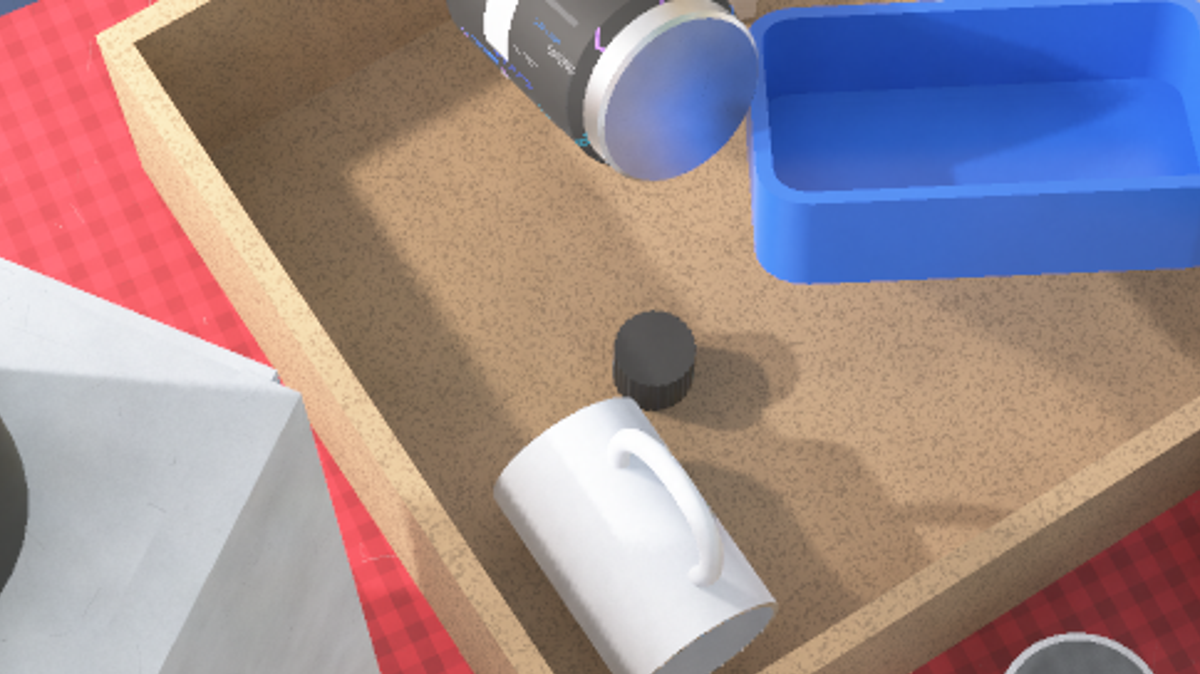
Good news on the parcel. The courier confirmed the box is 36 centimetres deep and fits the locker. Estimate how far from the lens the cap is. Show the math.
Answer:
True size: about 3.7 cm
Endpoints: (613, 360), (695, 360)
Size in pixels = 695 - 613 = 82 px
Focal length: about 2450 px
Distance from the camera = focal length * true size / size in pixels = 2450 * 3.7 / 82 = 110.5 cm
